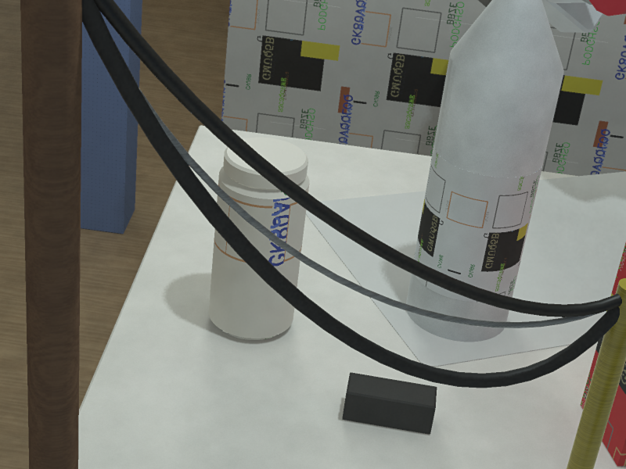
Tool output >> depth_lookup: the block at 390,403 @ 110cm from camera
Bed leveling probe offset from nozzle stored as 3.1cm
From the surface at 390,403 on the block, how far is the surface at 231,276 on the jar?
21.2cm

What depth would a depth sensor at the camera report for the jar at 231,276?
117.7cm

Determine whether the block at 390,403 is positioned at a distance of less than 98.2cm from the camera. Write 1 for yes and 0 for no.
0

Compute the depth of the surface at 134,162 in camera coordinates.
338.5cm

